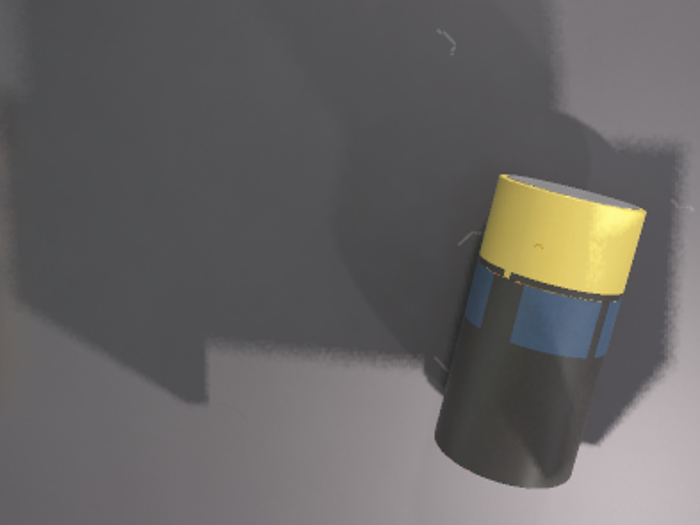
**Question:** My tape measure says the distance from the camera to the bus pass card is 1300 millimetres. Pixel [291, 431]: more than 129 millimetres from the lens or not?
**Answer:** yep

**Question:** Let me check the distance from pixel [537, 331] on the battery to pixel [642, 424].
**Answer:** 42 millimetres

